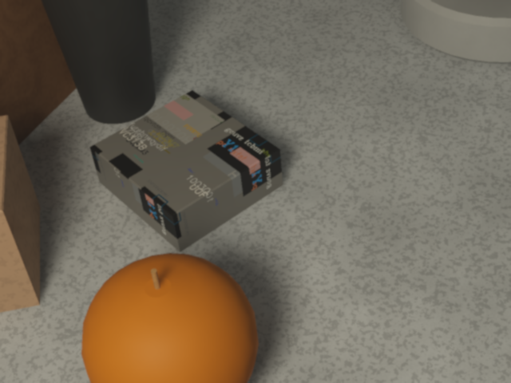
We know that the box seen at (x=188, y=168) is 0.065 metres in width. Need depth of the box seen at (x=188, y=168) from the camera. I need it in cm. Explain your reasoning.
True span = 6.5 cm (from the question)
Opposite edges: (126, 205), (246, 126)
Span in pixels = sqrt((246 - 126)**2 + (205 - 126)**2) = 144 px
Focal length ~ 870 px
Distance from the camera = focal length * true span / span in pixels = 870 * 6.5 / 144 = 39.3 cm
